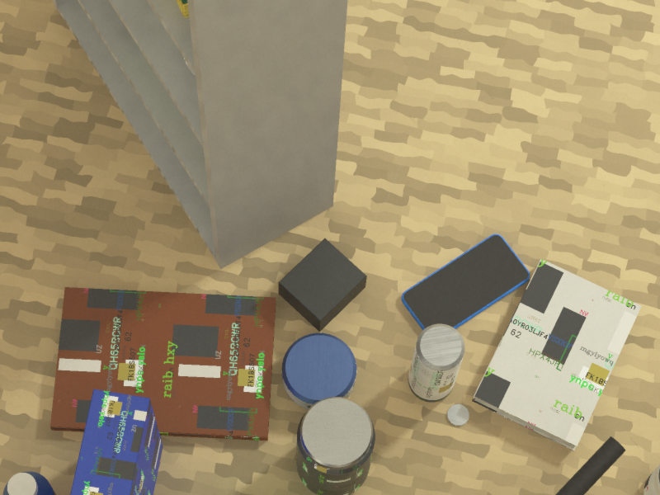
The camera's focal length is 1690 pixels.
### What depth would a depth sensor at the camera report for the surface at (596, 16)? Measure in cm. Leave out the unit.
212

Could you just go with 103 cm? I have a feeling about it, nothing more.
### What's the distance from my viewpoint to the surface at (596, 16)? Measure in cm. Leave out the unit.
212

